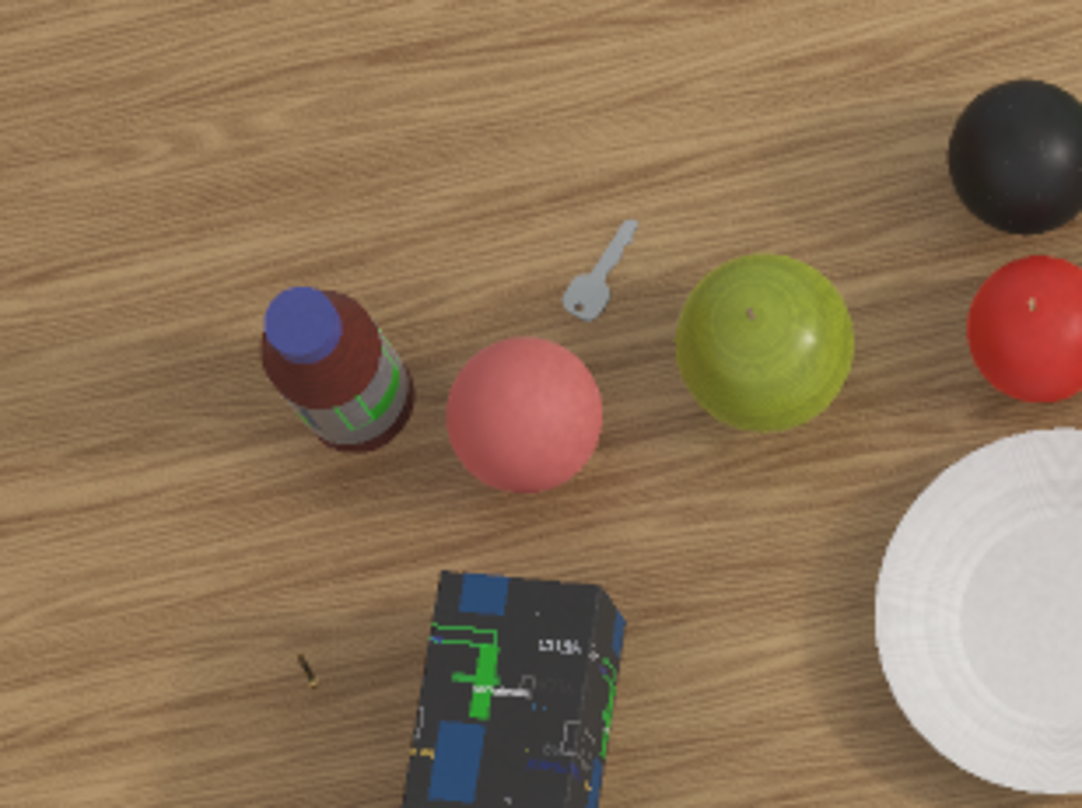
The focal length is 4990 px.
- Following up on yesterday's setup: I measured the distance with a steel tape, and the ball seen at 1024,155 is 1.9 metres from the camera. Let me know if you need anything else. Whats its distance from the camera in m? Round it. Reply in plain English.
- 1.9 metres from the camera.
